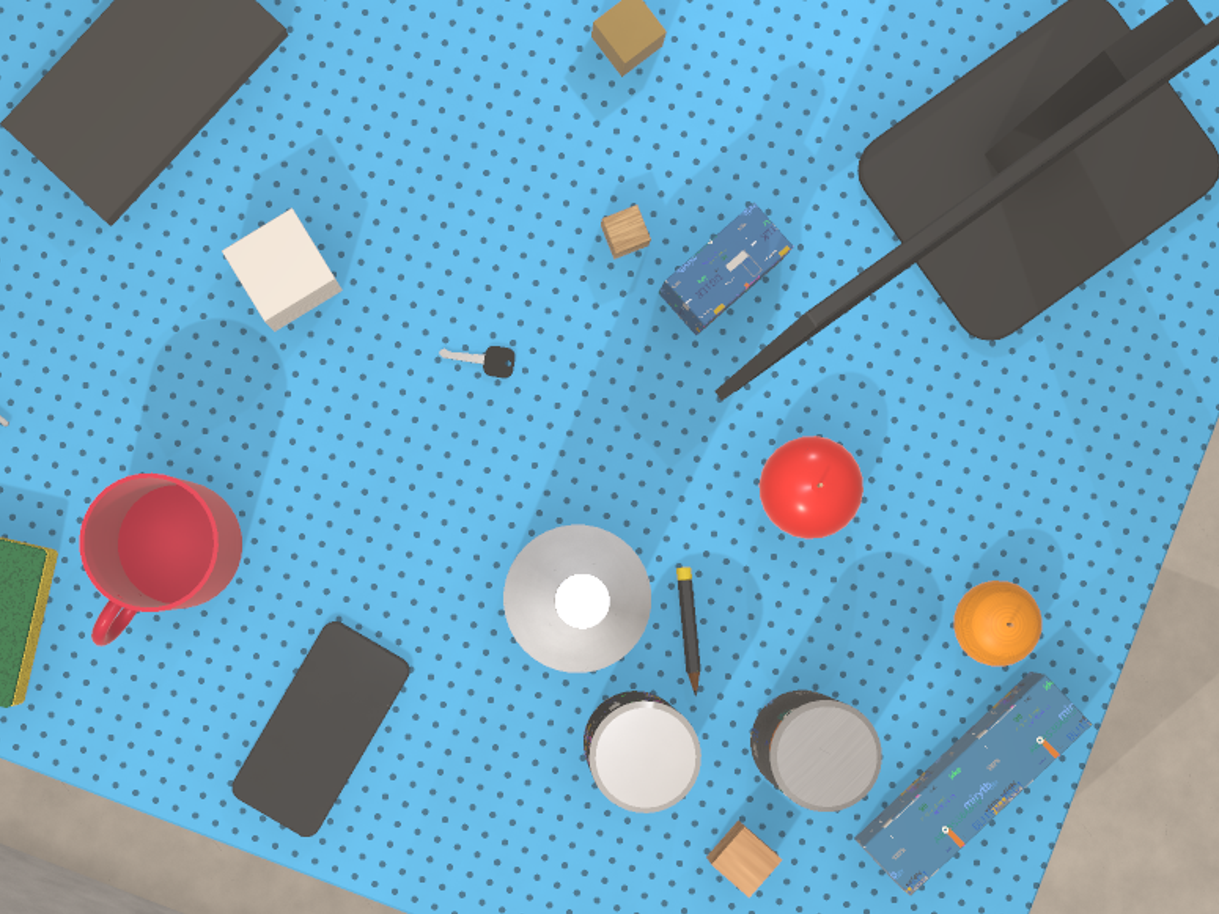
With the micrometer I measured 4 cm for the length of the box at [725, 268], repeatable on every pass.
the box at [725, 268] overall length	4 cm
